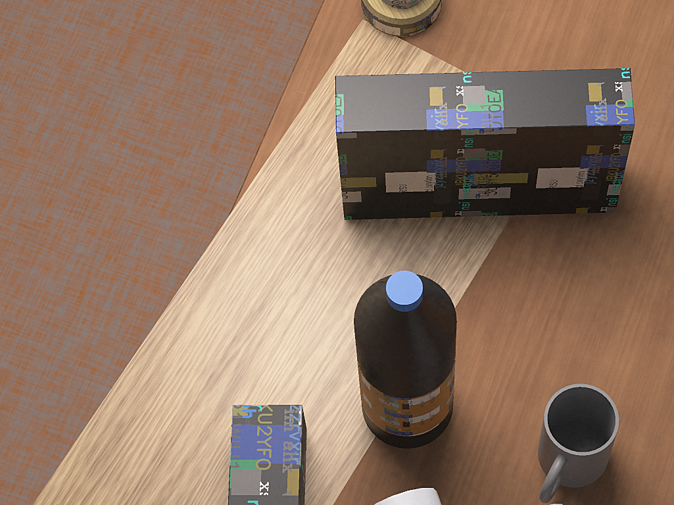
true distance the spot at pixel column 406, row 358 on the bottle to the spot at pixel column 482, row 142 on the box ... 0.26 m
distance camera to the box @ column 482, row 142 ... 1.81 m
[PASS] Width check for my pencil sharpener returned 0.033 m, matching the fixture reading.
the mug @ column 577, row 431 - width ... 0.07 m
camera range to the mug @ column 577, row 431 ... 1.87 m
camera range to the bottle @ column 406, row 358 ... 1.65 m
